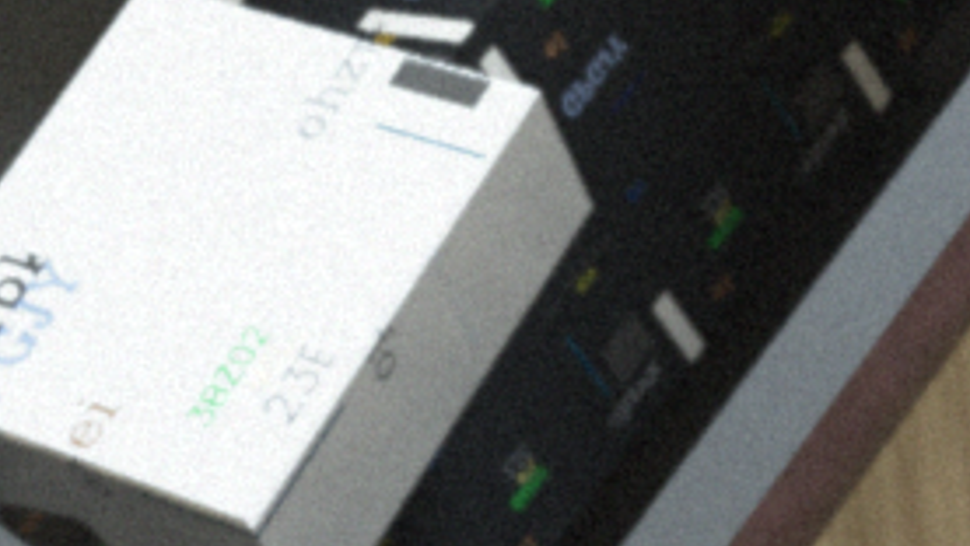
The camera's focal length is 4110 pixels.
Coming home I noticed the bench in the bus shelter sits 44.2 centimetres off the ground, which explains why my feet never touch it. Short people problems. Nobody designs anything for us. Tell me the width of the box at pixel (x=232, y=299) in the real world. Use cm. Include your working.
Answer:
Depth ≈ 59.4 cm
Edges: (26, 151), (450, 424)
Span in pixels = sqrt((450 - 26)^2 + (424 - 151)^2) = 504 px
Actual span = depth * span in pixels / focal length = 59.4 * 504 / 4110 = 7.3 cm
